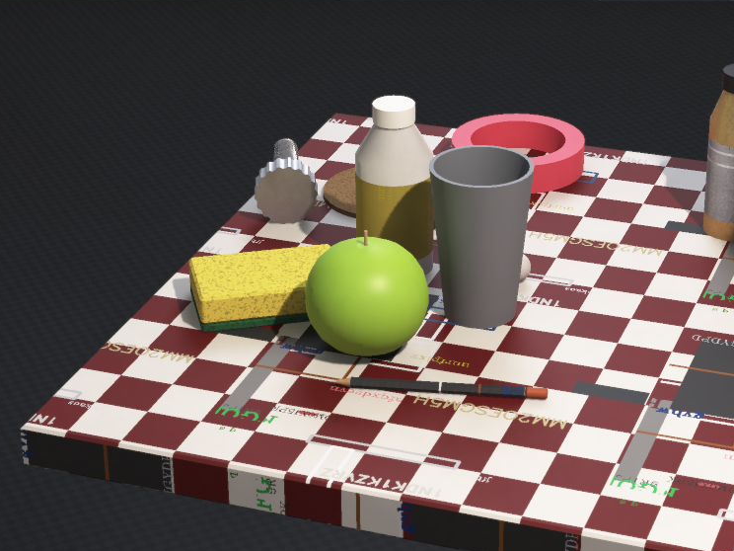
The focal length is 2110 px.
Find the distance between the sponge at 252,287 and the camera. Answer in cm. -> Approx. 145 cm.
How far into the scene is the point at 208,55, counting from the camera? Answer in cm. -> Approx. 384 cm.
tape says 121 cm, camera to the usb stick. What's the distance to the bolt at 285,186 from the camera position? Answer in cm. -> Approx. 159 cm.
